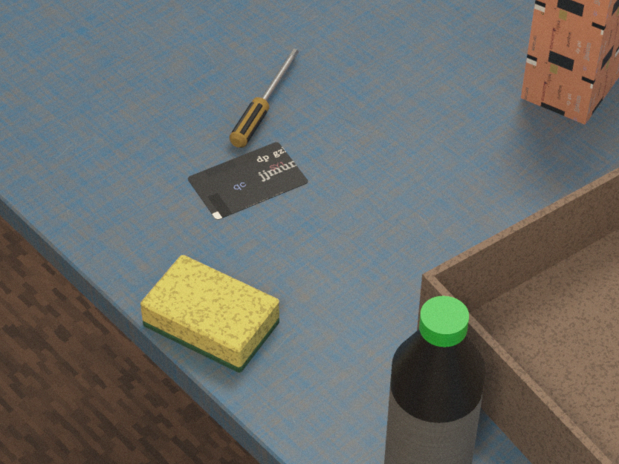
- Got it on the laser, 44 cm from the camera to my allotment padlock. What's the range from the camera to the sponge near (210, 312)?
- 115.3 cm
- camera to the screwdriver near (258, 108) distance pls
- 131.4 cm
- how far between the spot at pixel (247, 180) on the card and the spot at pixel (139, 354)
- 91.9 cm
